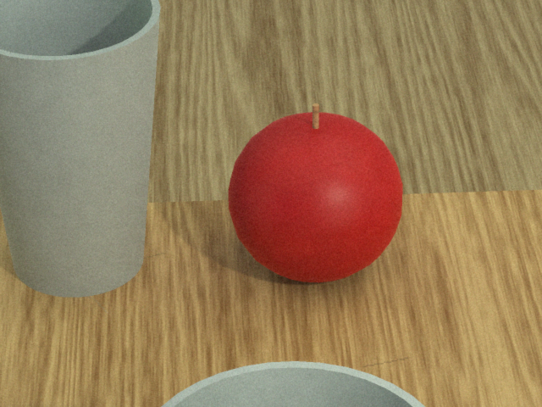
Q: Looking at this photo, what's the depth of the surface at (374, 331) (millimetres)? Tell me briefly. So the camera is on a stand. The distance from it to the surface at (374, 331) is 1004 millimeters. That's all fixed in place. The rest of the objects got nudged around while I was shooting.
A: 1004 millimeters from the camera.
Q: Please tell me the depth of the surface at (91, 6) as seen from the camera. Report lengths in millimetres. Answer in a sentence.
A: The camera is 1026 millimeters from the surface at (91, 6).
